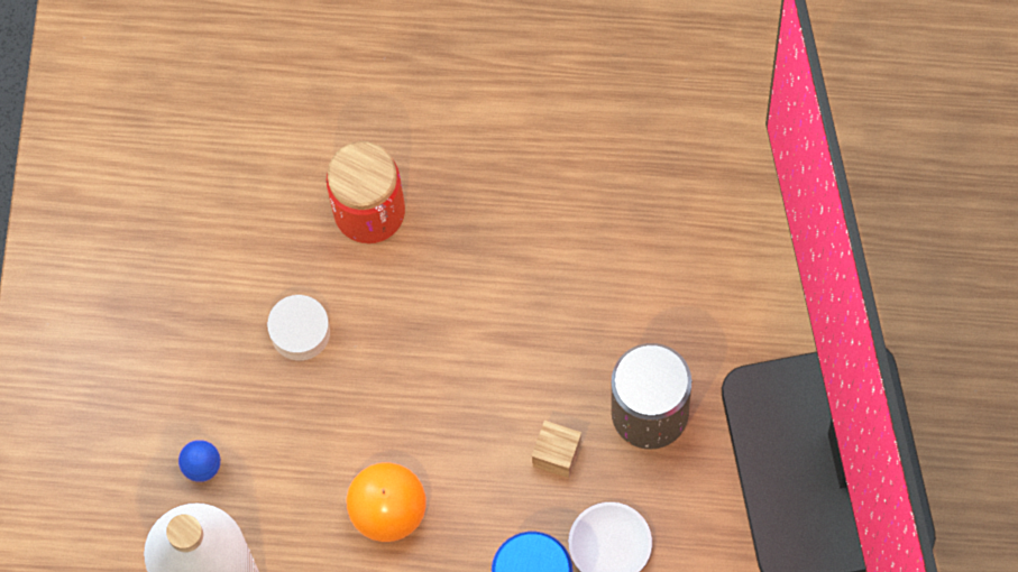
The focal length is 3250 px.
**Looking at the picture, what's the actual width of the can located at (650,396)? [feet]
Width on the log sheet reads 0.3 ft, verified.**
0.3 ft

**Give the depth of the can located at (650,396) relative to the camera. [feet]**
approx. 12.6 ft

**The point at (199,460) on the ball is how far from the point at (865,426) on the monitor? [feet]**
approx. 2.9 ft

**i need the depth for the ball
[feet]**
approx. 12.8 ft

